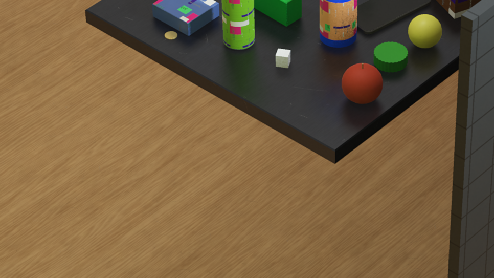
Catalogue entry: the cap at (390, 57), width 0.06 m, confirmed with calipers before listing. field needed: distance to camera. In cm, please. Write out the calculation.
Physical span: about 6.0 cm (from the question)
Opposite edges: (374, 57), (407, 57)
Apparent span = 407 - 374 = 33 px
Focal length: about 2060 px
Distance from the camera = focal length * physical span / apparent span = 2060 * 6.0 / 33 = 374.5 cm
